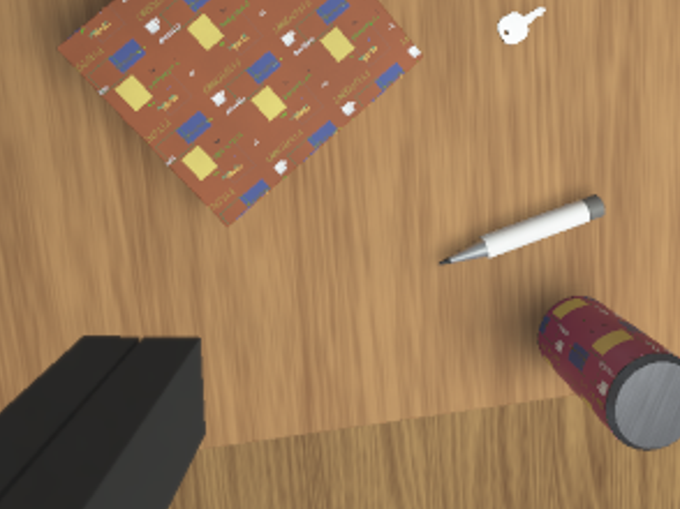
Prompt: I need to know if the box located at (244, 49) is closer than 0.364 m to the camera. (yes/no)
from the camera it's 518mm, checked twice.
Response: no

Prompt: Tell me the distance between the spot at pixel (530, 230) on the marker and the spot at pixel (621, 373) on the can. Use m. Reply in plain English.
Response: Measured point to point, the spot at pixel (530, 230) on the marker and the spot at pixel (621, 373) on the can are 0.167 m apart.

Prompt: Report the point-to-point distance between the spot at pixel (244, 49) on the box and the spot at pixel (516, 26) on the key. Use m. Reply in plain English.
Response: Measured point to point, the spot at pixel (244, 49) on the box and the spot at pixel (516, 26) on the key are 0.275 m apart.

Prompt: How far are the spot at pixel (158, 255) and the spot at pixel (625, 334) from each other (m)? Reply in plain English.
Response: The straight-line distance between the spot at pixel (158, 255) and the spot at pixel (625, 334) is 0.448 m.

